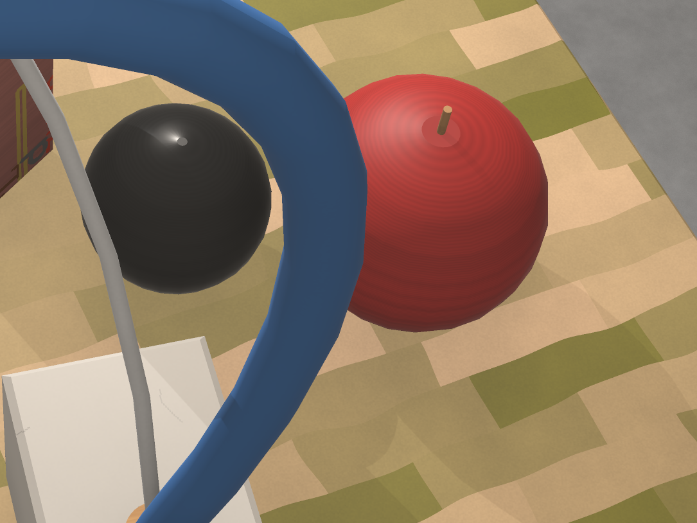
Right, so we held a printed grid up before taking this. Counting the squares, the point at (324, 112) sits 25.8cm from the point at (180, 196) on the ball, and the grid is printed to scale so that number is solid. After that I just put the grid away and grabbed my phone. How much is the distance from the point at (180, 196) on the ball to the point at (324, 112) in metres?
0.258 m
